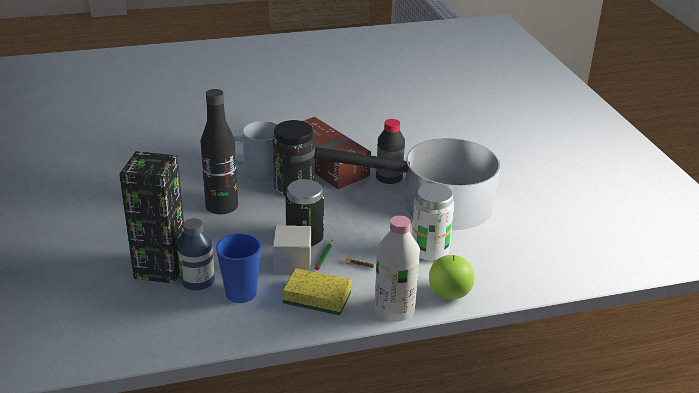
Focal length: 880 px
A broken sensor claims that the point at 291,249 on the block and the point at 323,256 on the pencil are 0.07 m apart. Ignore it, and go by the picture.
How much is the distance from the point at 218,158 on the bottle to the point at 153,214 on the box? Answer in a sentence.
They're about 0.21 m apart.
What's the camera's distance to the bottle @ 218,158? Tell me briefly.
1.55 m.
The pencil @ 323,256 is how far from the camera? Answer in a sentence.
It's roughly 1.5 m from the lens.
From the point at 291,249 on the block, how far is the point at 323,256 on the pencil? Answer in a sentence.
The distance is about 0.08 m.
